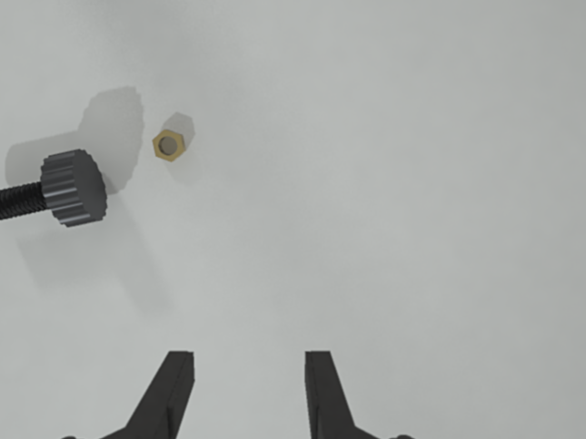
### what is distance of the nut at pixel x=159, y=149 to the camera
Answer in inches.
12.1 inches.

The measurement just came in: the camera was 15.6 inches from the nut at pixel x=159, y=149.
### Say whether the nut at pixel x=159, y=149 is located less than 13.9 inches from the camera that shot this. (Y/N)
N.

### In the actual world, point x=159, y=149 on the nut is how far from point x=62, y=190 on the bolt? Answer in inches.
3.4 inches.

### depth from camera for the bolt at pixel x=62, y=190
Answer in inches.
13.8 inches.

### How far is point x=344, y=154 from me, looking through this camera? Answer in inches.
16.4 inches.

